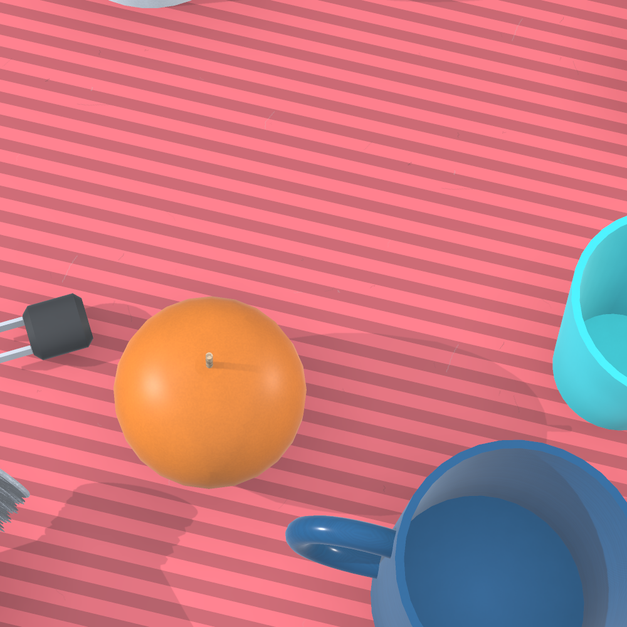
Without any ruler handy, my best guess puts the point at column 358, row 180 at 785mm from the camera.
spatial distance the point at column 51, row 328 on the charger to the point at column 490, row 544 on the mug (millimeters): 192
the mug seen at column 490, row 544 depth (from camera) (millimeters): 514
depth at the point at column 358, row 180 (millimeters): 570
